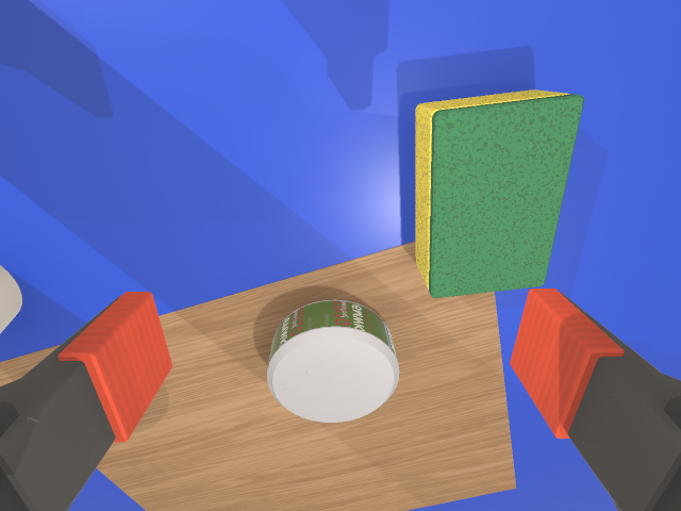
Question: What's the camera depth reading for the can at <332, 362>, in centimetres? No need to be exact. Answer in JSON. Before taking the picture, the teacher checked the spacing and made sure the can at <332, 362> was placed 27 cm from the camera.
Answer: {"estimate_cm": 27}

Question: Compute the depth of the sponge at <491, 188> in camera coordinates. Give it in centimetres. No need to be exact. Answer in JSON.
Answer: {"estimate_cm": 20}

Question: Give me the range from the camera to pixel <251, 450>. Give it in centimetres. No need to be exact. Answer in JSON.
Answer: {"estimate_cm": 39}

